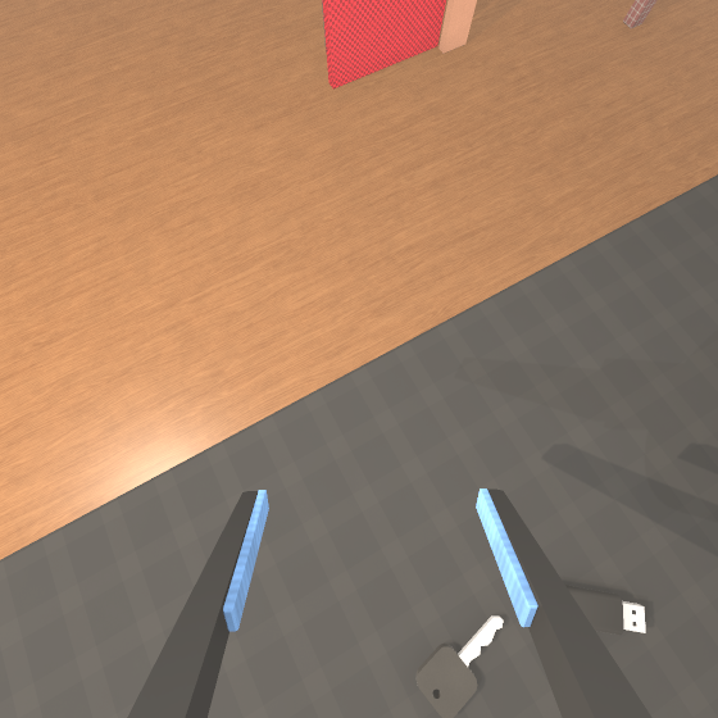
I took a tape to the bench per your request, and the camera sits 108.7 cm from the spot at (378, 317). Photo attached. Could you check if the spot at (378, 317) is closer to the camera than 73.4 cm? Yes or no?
no
